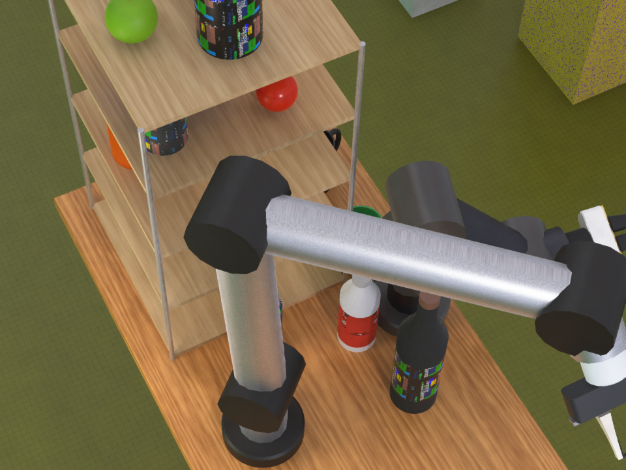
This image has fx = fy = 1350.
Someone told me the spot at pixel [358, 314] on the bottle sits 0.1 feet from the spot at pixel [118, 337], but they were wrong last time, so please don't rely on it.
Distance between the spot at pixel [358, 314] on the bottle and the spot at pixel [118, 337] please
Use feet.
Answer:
4
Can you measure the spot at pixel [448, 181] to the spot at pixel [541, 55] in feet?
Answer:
5.8
